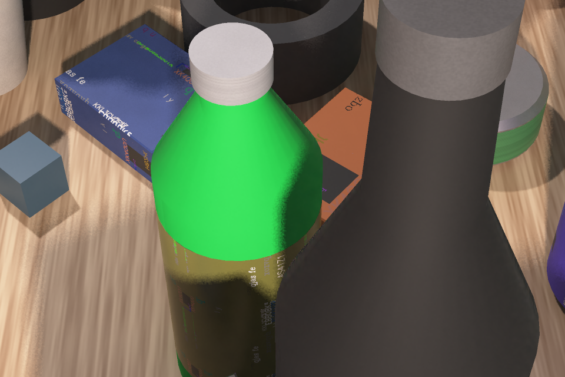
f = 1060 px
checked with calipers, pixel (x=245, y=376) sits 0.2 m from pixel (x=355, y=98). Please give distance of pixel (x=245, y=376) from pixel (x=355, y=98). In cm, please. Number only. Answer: 20
